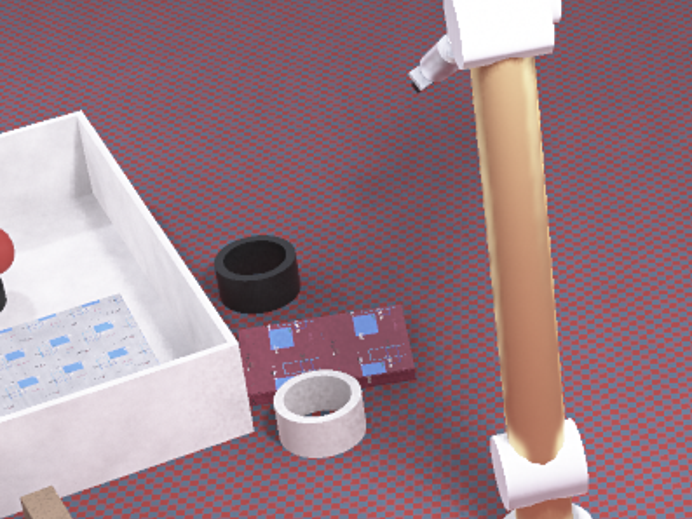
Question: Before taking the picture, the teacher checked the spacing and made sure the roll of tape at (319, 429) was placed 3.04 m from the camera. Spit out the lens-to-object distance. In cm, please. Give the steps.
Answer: Depth = 304.0 cm (given)
Answer: 304.0 cm
